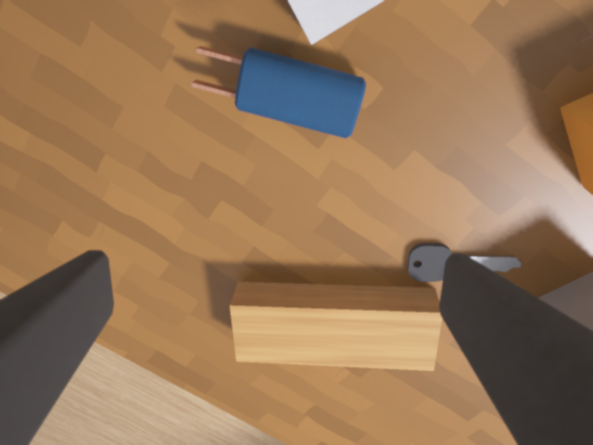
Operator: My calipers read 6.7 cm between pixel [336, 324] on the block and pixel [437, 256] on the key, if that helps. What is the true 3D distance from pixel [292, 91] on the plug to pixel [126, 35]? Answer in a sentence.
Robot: A string stretched from pixel [292, 91] on the plug to pixel [126, 35] would measure 8.4 cm.
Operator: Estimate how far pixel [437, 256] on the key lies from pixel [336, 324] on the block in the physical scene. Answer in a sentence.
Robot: In the real scene, pixel [336, 324] on the block and pixel [437, 256] on the key are separated by 6.7 cm, point to point.
